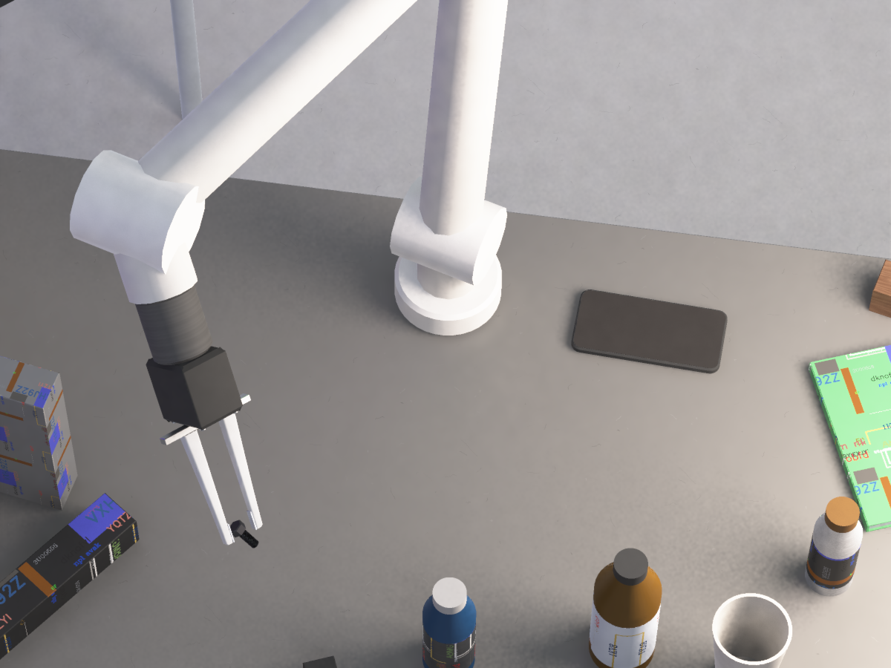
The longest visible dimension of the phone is 0.14 m.
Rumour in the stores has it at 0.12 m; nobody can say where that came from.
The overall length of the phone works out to 0.14 m.
